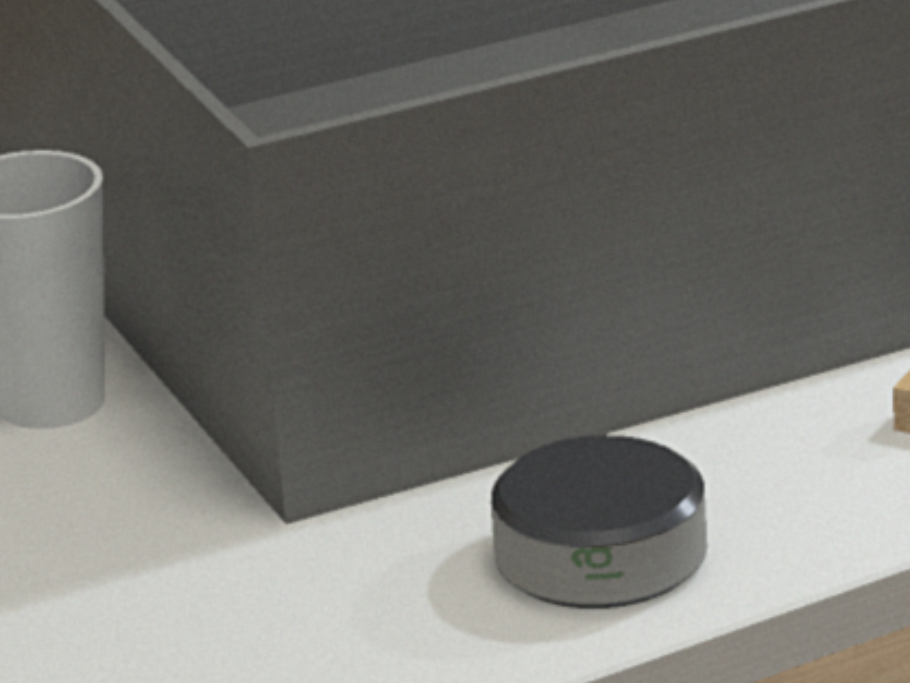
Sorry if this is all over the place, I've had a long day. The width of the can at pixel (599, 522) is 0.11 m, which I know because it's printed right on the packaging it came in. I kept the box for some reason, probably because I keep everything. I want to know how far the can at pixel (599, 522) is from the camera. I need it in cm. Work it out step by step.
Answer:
True size ~ 11.0 cm, as given
Endpoints: (492, 521), (705, 521)
Size in the image = 705 - 492 = 213 px
Focal length ~ 4210 px
Depth = focal length * true size / size in the image = 4210 * 11.0 / 213 = 217.4 cm
